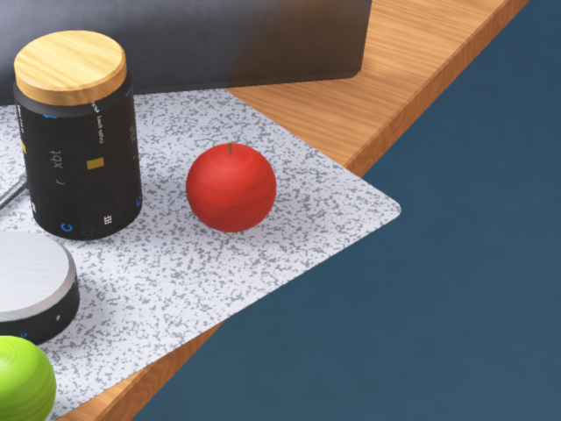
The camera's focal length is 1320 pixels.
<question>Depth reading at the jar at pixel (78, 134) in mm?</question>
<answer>852 mm</answer>
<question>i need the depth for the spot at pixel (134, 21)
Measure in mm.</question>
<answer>978 mm</answer>
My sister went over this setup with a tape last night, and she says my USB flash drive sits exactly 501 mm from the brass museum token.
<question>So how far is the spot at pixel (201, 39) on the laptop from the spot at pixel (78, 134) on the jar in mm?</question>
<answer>188 mm</answer>
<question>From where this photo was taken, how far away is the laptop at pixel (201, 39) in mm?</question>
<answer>1008 mm</answer>
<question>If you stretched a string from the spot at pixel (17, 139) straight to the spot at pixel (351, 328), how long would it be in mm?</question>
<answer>877 mm</answer>
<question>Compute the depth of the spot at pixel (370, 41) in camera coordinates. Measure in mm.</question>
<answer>1120 mm</answer>
